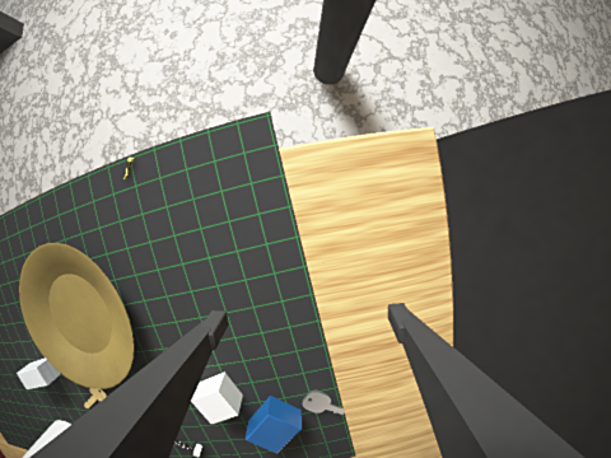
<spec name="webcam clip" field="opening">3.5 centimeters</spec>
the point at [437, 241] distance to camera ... 24.9 centimeters
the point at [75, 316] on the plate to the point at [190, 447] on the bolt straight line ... 18.4 centimeters
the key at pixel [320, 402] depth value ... 26.3 centimeters
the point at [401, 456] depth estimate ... 28.3 centimeters
